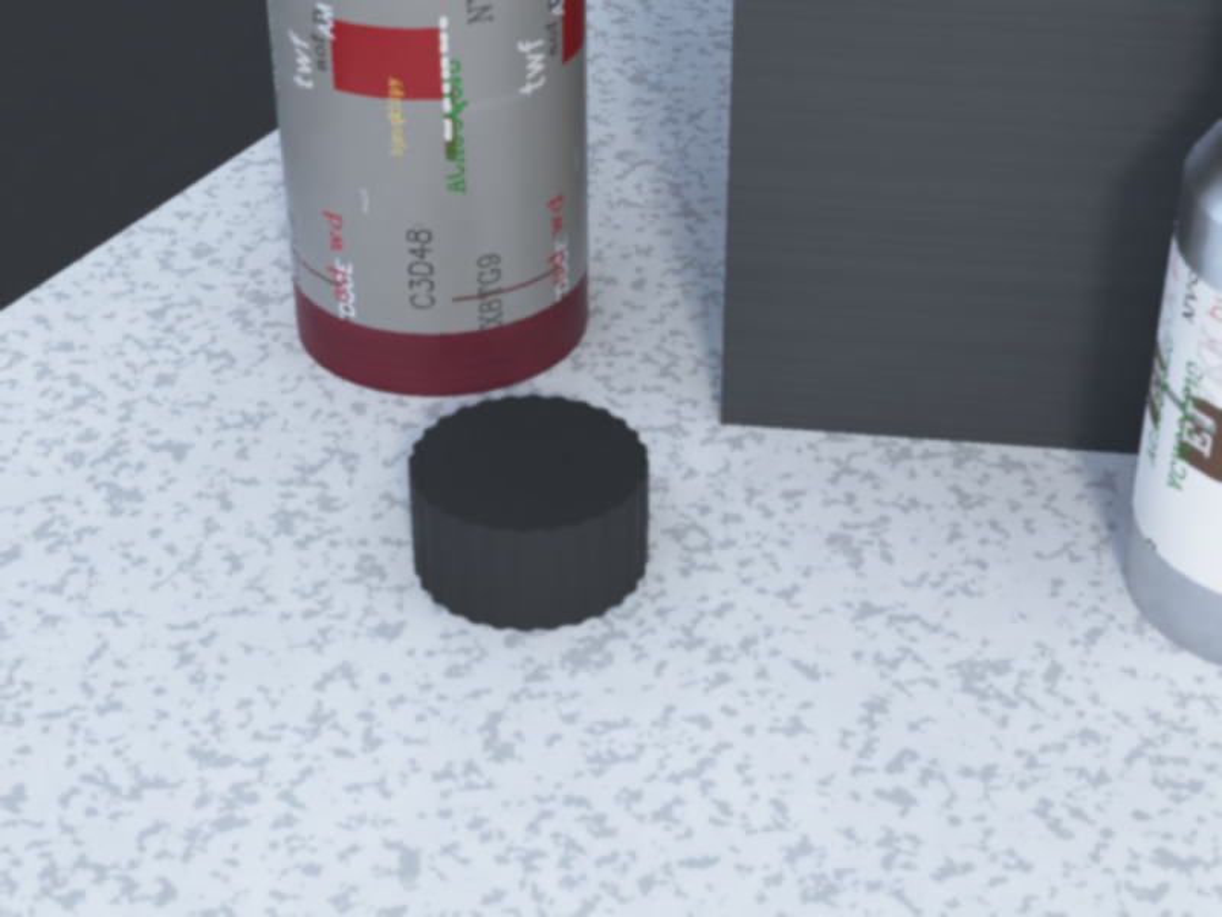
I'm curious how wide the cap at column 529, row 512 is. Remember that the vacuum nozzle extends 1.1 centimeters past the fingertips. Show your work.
Depth ≈ 41.3 cm
Opposite edges: (411, 513), (648, 513)
Size in the image = 648 − 411 = 237 px
Focal length ≈ 2360 px
True size = depth × size in the image ÷ focal length = 41.3 × 237 ÷ 2360 = 4.1 cm
